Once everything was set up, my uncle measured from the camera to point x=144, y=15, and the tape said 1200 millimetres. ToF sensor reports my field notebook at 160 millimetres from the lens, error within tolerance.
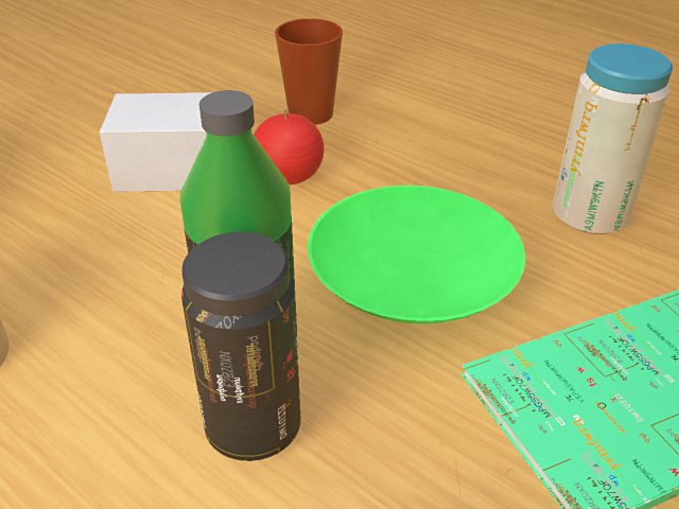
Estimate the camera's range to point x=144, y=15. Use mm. 1200 millimetres
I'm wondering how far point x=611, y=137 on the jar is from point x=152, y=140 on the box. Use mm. approx. 447 millimetres
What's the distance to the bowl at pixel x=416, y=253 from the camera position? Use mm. approx. 726 millimetres
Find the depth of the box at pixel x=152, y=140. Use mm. approx. 776 millimetres
